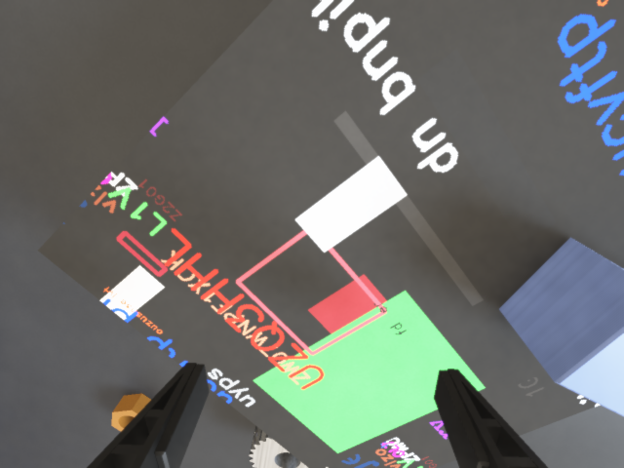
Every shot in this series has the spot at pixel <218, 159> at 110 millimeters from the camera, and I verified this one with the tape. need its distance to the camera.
110 millimeters
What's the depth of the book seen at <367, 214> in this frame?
~115 millimeters
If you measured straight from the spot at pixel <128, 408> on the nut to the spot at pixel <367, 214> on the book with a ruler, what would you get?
~215 millimeters
